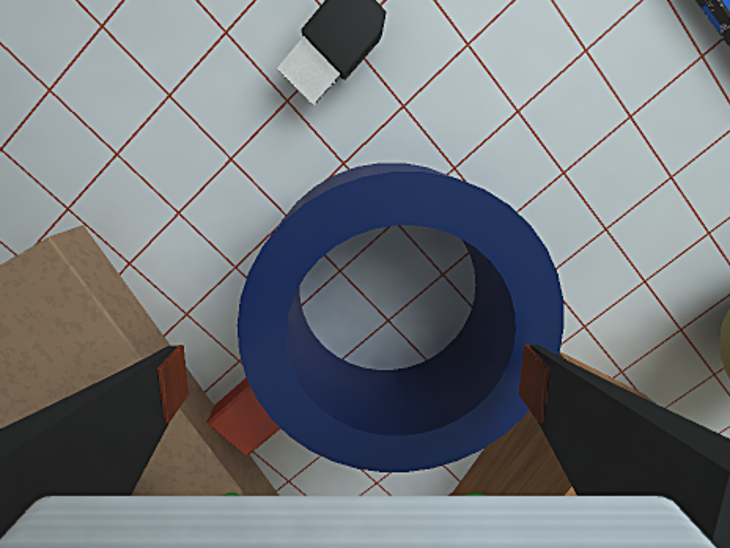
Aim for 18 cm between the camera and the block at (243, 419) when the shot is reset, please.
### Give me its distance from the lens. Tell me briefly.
Depth: 19.2 cm.

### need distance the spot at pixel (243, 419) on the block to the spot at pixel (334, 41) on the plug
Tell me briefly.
It's about 15.2 cm.

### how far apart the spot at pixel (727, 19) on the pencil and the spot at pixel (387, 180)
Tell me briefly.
Just about 13.8 cm.

